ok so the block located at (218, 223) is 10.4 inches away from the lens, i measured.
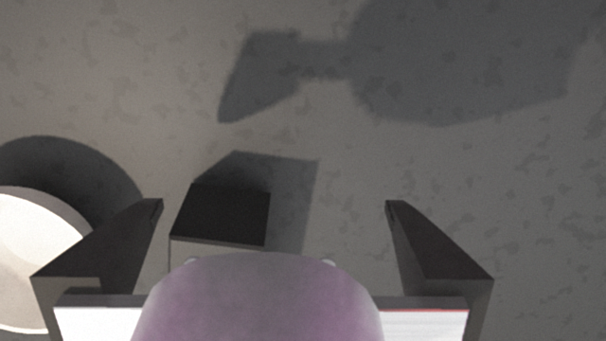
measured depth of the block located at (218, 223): 10.4 inches
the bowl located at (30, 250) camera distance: 12.6 inches
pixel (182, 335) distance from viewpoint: 4.6 inches
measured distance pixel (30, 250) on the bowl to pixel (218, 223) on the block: 6 inches
